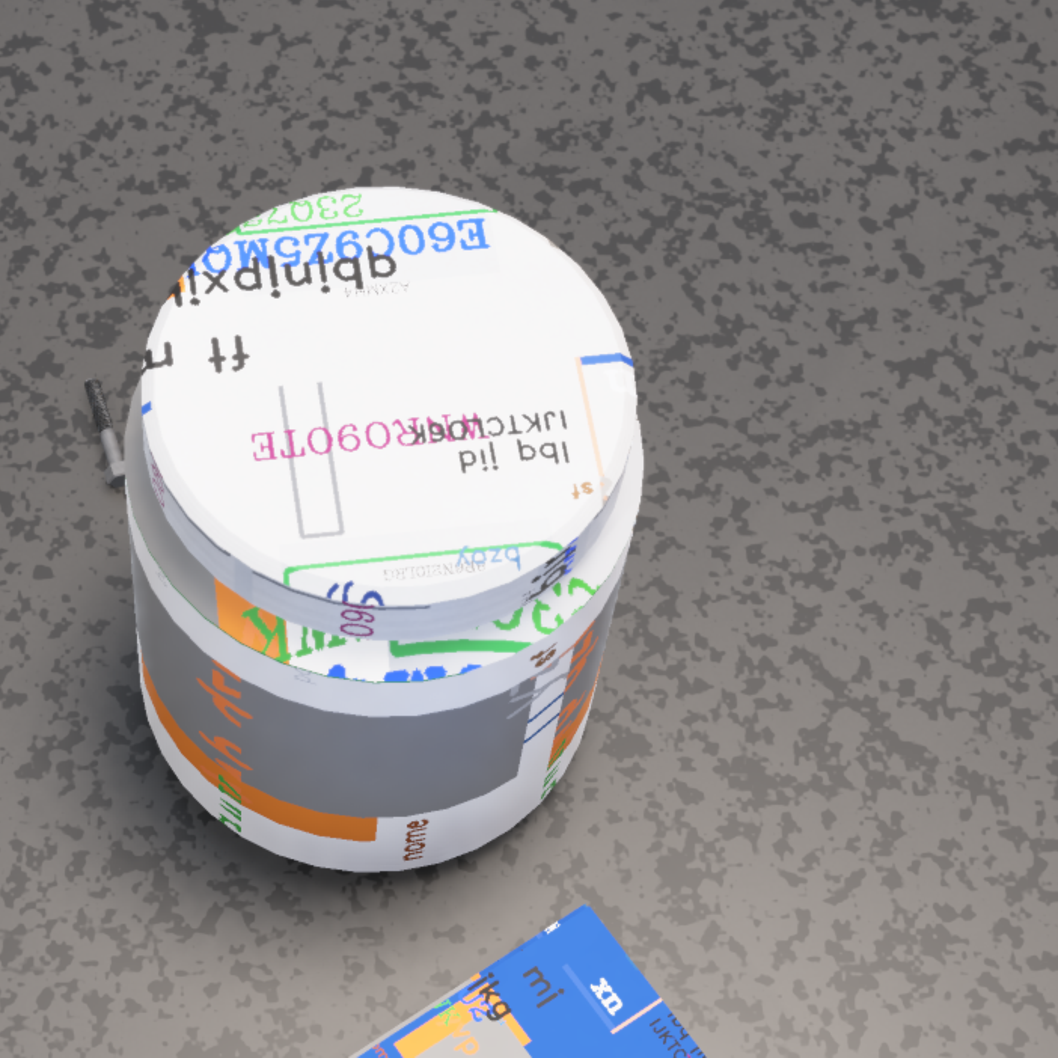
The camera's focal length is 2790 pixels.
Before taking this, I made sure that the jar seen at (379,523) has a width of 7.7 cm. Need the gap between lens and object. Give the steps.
Real span = 7.7 cm (as stated)
Opposite edges: (130, 529), (632, 529)
Span in pixels = 632 − 130 = 502 px
Distance from the camera = focal length × real span ÷ span in pixels = 2790 × 7.7 ÷ 502 = 42.8 cm
